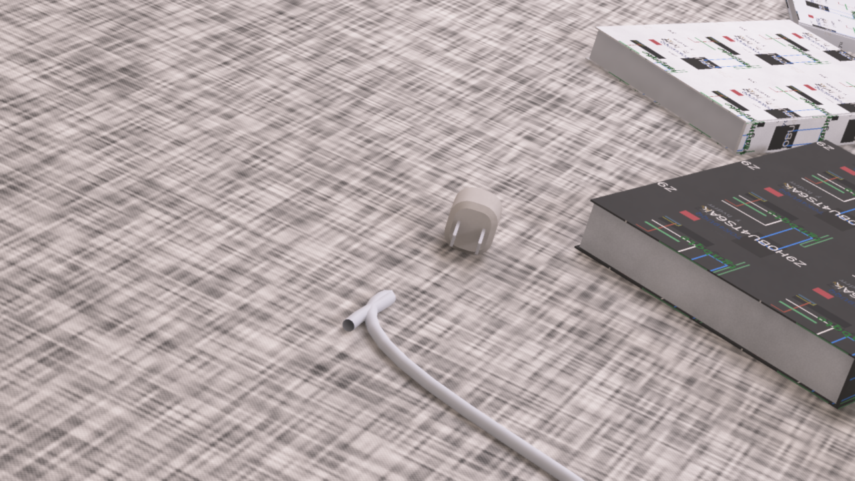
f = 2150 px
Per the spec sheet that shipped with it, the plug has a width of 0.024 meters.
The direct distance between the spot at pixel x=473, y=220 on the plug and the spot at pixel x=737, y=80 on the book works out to 0.35 meters.
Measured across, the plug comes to 0.024 meters.
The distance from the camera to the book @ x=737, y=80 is 1.334 meters.
